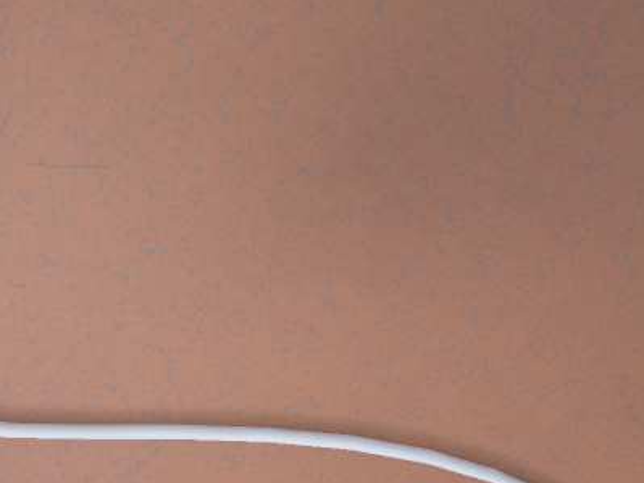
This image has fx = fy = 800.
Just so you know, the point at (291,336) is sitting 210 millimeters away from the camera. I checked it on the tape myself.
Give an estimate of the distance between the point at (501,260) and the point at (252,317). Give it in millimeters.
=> 66 millimeters
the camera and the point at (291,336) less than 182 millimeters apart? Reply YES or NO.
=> NO
